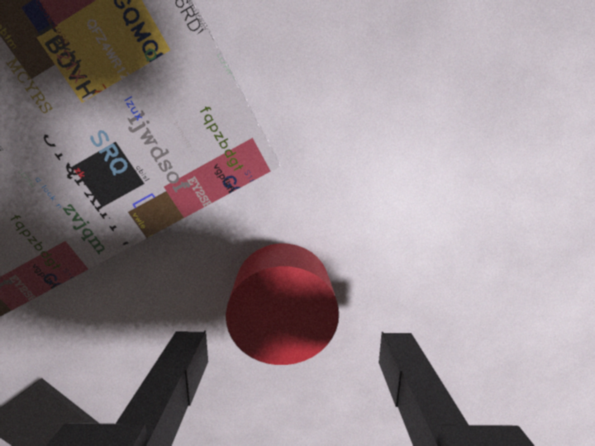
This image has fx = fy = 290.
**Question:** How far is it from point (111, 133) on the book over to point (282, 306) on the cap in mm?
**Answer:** The Euclidean distance from point (111, 133) on the book to point (282, 306) on the cap measures 110 millimetres.

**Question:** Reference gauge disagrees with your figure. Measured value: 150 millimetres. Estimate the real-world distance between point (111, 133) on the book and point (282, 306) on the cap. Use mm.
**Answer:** Between point (111, 133) on the book and point (282, 306) on the cap, the distance is 150 millimetres.

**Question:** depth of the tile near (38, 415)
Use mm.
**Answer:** The camera depth at the tile near (38, 415) is 248 millimetres.

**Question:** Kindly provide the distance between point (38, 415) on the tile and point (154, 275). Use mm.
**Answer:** A straight line from point (38, 415) on the tile to point (154, 275) would be 170 millimetres long.

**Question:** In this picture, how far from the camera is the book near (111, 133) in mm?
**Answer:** Seen from the camera, the book near (111, 133) lies at a depth of 175 millimetres.

